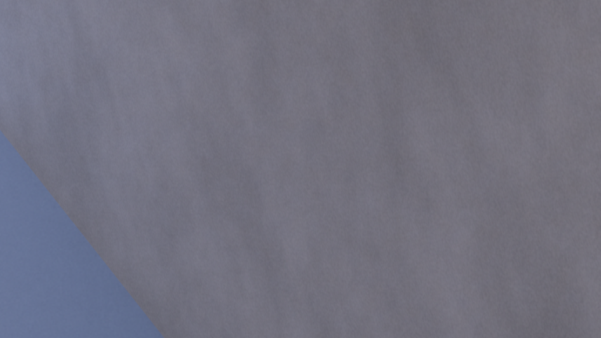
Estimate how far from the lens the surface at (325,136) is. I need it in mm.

739 millimetres

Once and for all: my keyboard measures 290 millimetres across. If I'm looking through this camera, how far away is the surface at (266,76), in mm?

766 millimetres

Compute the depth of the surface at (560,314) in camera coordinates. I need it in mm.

639 millimetres

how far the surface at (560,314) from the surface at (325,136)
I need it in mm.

114 millimetres

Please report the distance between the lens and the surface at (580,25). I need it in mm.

602 millimetres

